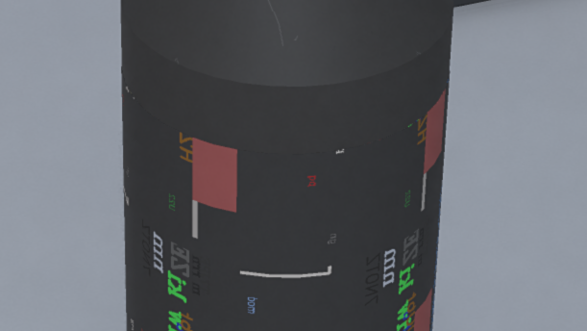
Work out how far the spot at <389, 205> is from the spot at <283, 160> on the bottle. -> roughly 1 inch
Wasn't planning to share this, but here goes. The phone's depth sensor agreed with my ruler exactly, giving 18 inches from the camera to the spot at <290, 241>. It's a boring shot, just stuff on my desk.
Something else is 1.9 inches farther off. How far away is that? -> 19.9 inches
